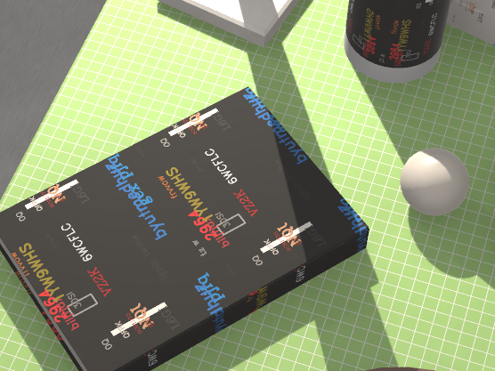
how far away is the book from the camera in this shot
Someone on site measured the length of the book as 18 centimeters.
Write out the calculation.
True span ≈ 18.0 cm, as given
Endpoints: (40, 311), (309, 157)
Span in pixels = √((309 - 40)² + (311 - 157)²) = 310 px
Focal length ≈ 1410 px
Distance from the camera = focal length × true span / span in pixels = 1410 × 18.0 / 310 = 81.9 cm
